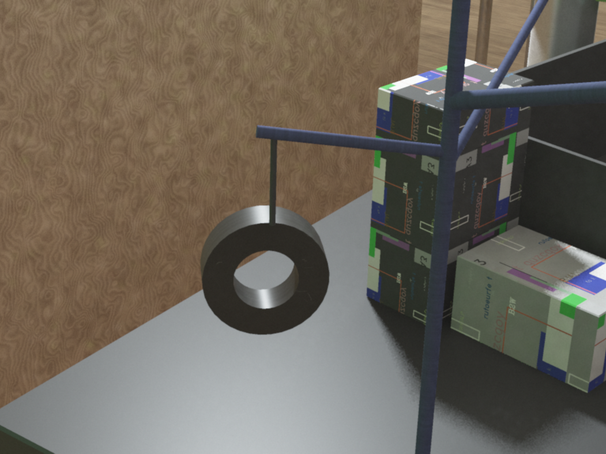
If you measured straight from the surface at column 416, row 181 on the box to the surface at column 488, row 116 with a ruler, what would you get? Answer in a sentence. I get 6.6cm.
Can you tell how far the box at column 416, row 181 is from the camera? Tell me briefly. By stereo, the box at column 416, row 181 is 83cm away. According to the information above, 83cm.
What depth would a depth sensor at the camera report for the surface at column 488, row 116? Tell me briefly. 82.7cm.
